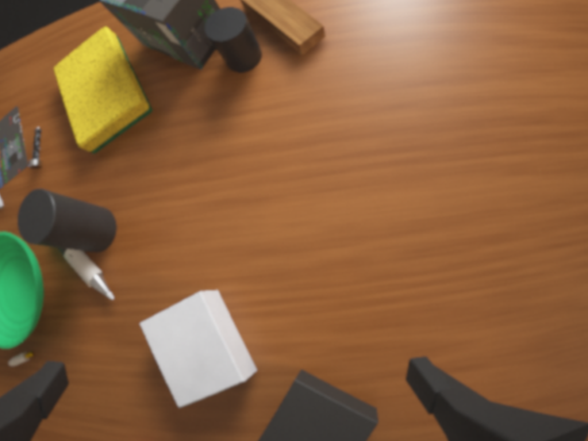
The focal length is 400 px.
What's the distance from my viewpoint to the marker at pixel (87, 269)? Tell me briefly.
The z-distance from the camera to the marker at pixel (87, 269) is 29.5 cm.
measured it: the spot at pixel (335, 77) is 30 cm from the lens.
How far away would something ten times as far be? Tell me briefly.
Going by the figure you gave, it's 300 cm.
